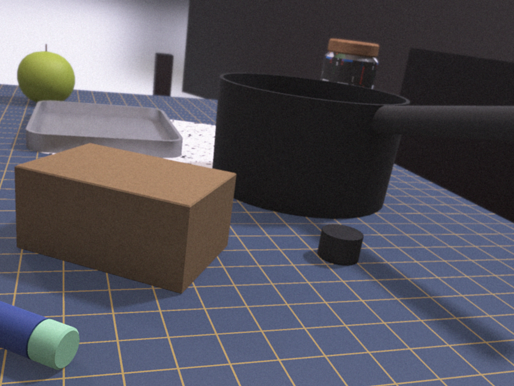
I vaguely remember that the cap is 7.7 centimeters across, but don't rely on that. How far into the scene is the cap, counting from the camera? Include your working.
Actual size: about 2.7 cm
Edges: (319, 240), (360, 249)
Apparent size = sqrt((360 - 319)^2 + (249 - 240)^2) = 42 px
Focal length: about 530 px
Distance from the camera = focal length * actual size / apparent size = 530 * 2.7 / 42 = 34.1 cm
